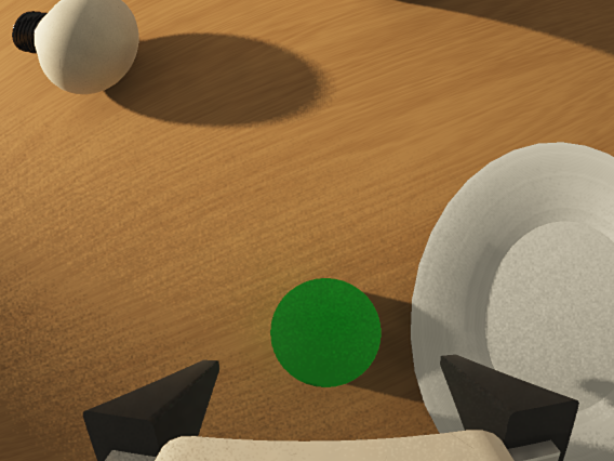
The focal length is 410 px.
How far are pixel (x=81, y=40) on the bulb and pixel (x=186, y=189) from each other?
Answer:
My estimate is 9.1 cm.
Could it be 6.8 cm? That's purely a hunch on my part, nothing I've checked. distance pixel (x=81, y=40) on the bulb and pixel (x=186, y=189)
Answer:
approx 9.1 cm
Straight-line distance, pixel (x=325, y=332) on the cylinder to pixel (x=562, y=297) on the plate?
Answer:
Around 11.5 cm.
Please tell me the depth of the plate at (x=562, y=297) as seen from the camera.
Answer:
The camera is 16.6 cm from the plate at (x=562, y=297).
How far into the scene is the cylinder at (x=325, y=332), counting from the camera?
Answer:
It's about 14.8 cm away.
